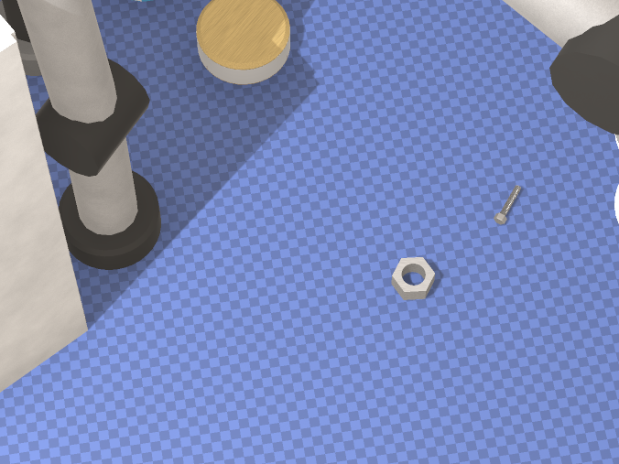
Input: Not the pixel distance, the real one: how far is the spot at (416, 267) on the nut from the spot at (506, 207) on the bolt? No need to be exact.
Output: Approximately 0.1 metres
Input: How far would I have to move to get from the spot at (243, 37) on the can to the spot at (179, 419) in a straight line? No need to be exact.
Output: Approximately 0.4 metres
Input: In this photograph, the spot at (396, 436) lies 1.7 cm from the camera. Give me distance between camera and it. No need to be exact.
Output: 1.7 cm can't be right. It looks like about 1.7 metres.
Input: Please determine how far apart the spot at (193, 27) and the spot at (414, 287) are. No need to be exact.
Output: Approximately 0.3 metres
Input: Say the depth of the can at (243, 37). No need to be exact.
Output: Approximately 1.8 metres
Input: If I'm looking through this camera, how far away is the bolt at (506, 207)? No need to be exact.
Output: Approximately 1.8 metres
